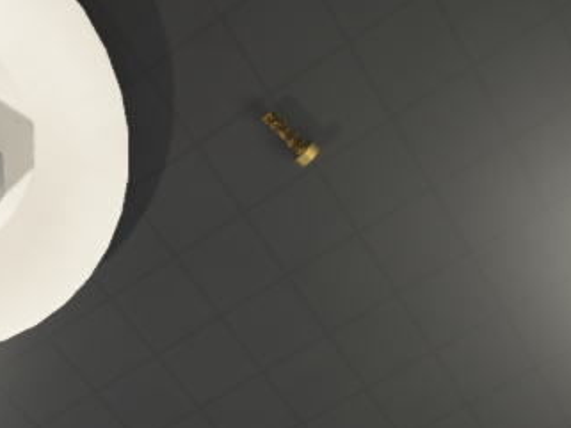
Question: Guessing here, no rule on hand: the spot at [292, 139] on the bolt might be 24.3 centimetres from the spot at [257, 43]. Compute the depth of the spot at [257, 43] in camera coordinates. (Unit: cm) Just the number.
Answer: 31.4

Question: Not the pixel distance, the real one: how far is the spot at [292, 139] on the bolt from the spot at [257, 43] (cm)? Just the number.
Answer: 4.1

